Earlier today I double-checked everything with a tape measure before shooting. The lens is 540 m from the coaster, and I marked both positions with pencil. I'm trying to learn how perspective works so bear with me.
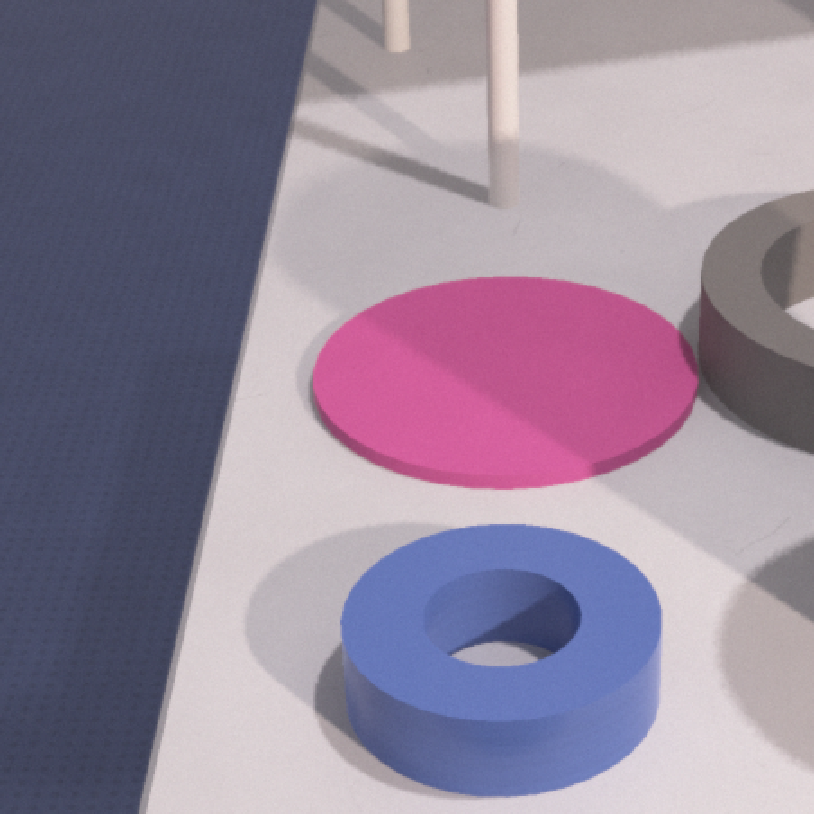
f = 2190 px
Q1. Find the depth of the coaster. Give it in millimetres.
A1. That 540 m doesn't fit this picture. I'd estimate 545 mm.

